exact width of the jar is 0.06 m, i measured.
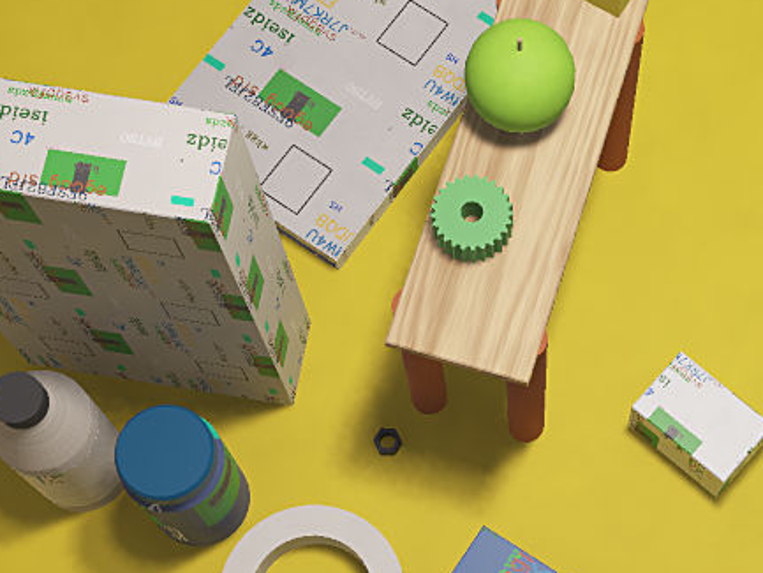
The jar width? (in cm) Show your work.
Physical size = 6.0 cm (as stated)
There's nothing to calculate: the width is 6.0 cm.
